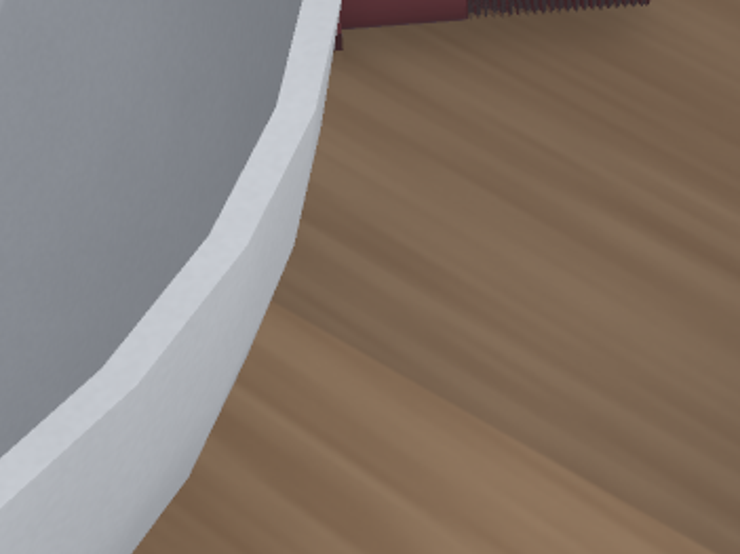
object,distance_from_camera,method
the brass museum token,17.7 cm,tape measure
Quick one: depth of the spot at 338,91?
Approximately 29.6 cm
